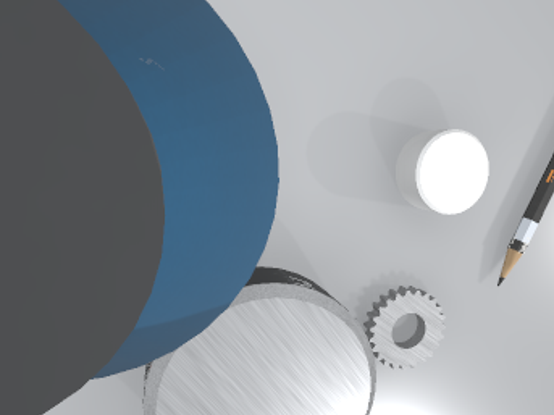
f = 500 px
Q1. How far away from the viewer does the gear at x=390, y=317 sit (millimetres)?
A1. 210 millimeters or so.

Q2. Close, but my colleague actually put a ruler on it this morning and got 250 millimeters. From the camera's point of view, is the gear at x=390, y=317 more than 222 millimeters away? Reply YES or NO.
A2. YES

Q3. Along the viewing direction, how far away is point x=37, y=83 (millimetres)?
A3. It's 37 millimeters away.

